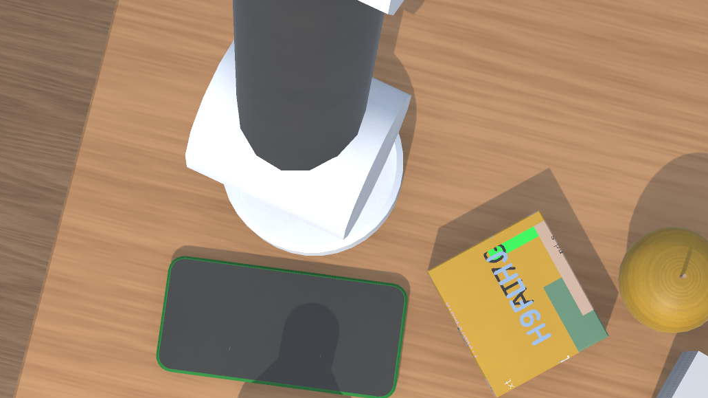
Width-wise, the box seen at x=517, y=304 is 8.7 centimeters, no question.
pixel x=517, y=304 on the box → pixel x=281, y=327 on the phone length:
16.3 centimeters.
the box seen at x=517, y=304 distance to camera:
101.4 centimeters.
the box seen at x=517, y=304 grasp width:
8.7 centimeters.
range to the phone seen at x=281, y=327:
103.4 centimeters.
